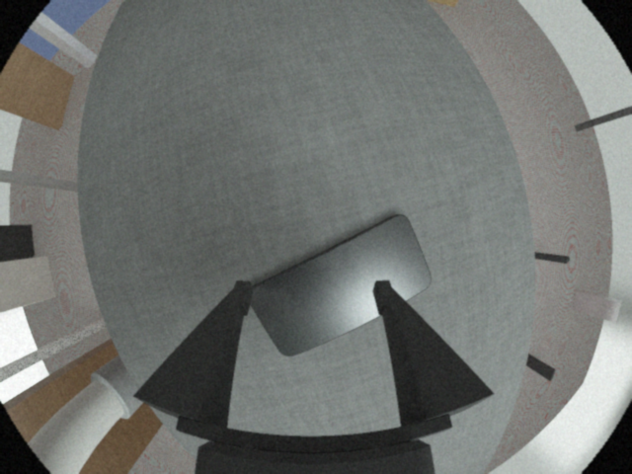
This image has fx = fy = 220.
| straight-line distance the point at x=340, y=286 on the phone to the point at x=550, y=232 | 200.3 cm |
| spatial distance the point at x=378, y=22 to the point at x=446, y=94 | 12.5 cm |
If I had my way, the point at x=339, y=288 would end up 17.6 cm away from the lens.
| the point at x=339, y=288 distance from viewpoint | 17.3 cm |
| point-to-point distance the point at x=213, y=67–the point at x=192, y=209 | 15.7 cm |
